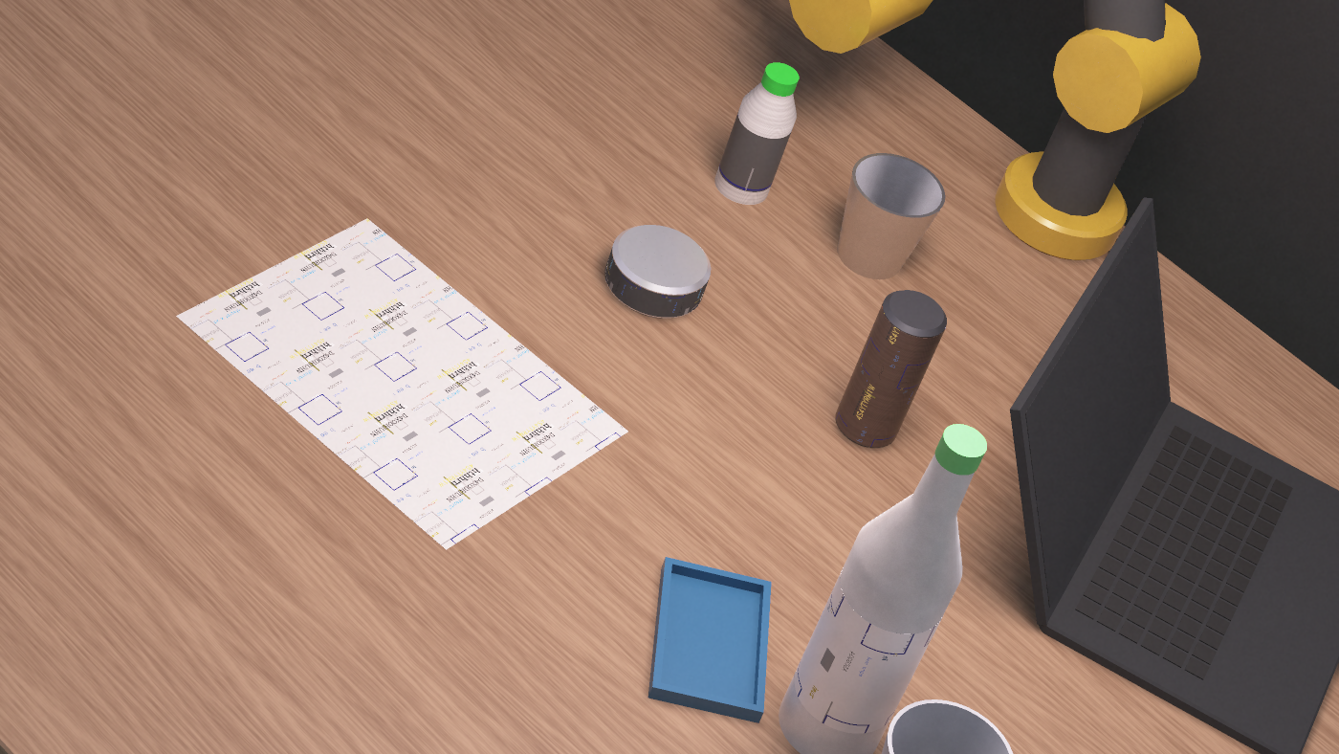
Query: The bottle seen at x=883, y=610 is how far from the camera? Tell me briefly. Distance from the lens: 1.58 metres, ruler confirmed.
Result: It's 1.58 metres.
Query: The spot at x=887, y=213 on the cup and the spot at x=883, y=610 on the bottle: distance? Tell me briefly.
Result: Straight line: 0.49 metres.
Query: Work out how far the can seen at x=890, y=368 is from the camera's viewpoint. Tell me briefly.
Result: Depth: 1.85 metres.
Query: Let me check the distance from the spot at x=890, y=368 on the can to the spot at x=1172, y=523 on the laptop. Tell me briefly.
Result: Straight line: 0.25 metres.
